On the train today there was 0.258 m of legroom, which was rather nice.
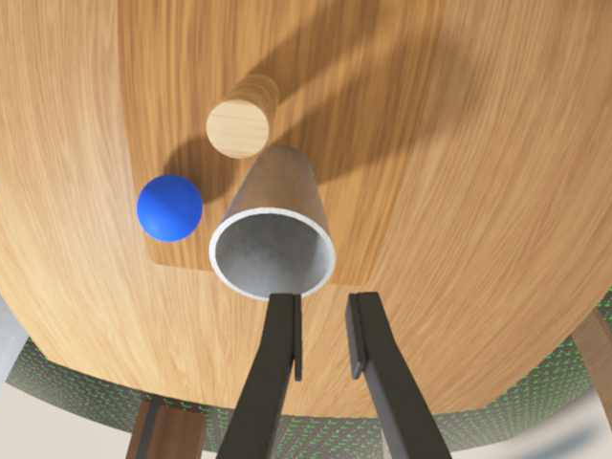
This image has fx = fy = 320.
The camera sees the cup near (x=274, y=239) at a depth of 0.232 m.
